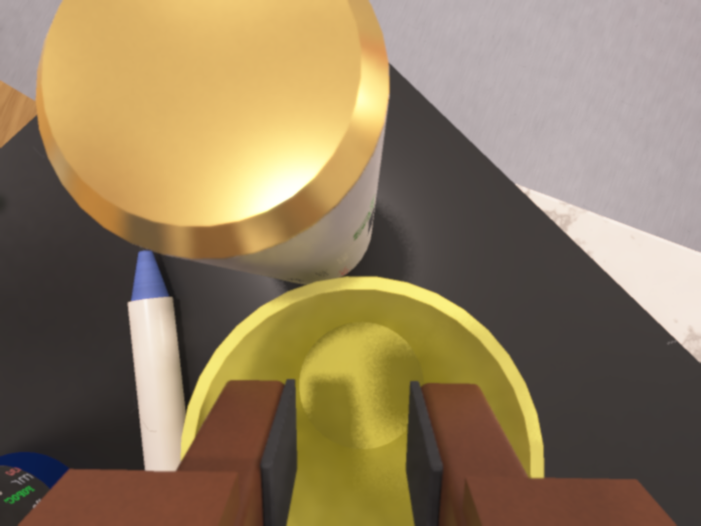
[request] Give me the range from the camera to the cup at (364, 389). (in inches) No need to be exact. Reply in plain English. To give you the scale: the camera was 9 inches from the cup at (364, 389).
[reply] You said it's 9 inches.
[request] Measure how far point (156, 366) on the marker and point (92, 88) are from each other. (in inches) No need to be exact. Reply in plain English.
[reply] I get 7 inches.
